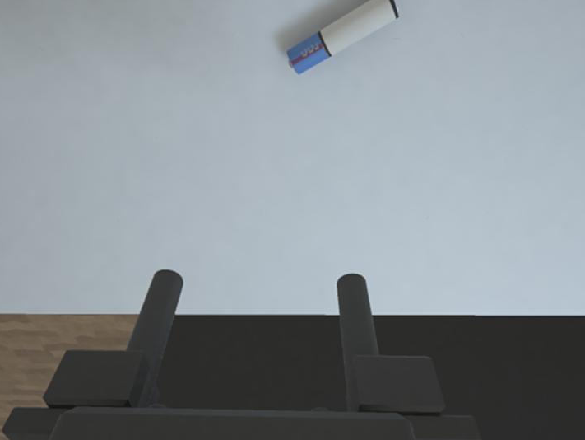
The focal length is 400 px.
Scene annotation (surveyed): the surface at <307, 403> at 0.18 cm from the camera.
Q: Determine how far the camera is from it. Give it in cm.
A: I think there's been a mix-up: it looks like 56.1 cm, not 0.18 cm.
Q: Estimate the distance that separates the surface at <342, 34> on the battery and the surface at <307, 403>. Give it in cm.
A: Around 52.3 cm
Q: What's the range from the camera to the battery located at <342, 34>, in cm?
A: Around 15.3 cm
